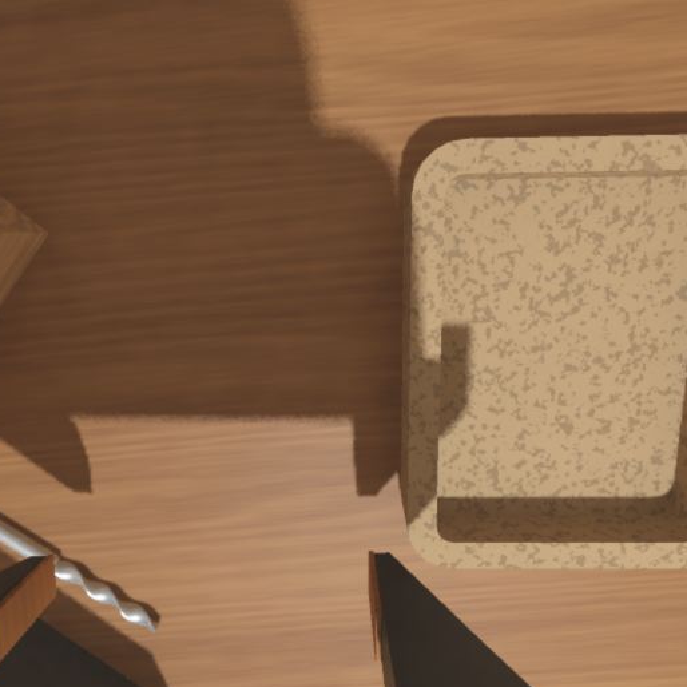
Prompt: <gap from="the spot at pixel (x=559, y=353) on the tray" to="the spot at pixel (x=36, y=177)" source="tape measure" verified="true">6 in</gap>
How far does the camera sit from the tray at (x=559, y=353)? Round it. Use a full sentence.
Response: The range from the camera to the tray at (x=559, y=353) is 5 in.

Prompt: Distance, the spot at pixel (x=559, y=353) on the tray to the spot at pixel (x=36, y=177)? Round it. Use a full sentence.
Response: The vector from the spot at pixel (x=559, y=353) on the tray to the spot at pixel (x=36, y=177) has a length of 6 in.

